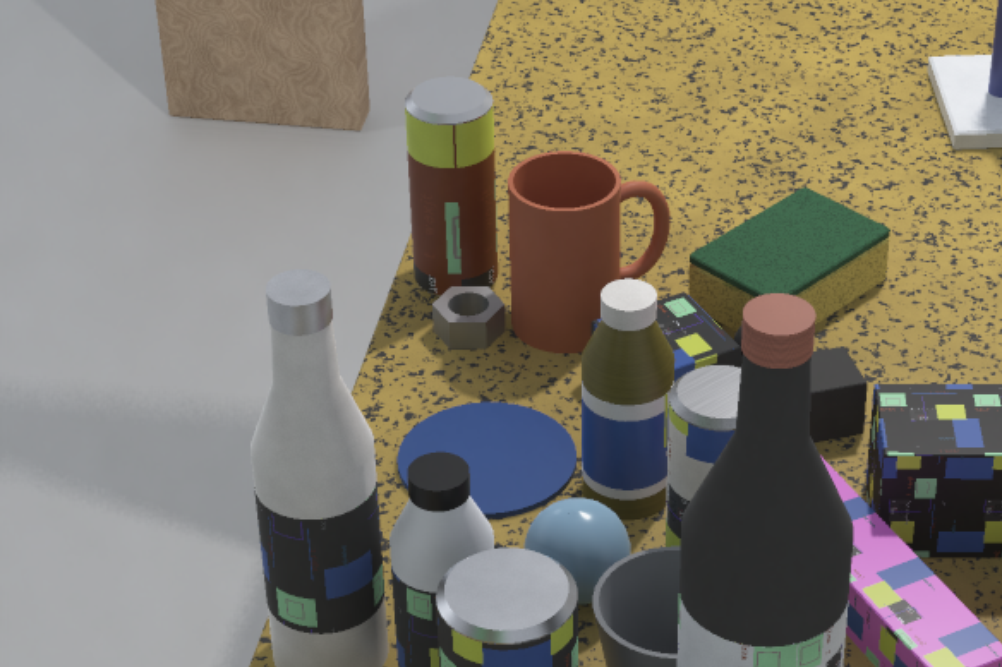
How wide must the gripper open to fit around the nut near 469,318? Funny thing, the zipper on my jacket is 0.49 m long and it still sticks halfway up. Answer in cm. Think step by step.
Depth ~ 148.9 cm
Edges: (433, 318), (503, 318)
Span in pixels = 503 - 433 = 70 px
Focal length ~ 2450 px
Real span = depth * span in pixels / focal length = 148.9 * 70 / 2450 = 4.3 cm
